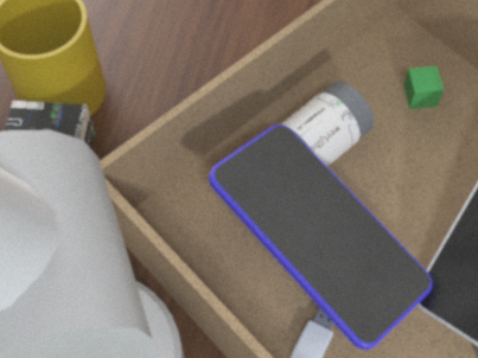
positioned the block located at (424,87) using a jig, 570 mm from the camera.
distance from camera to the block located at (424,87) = 570 mm
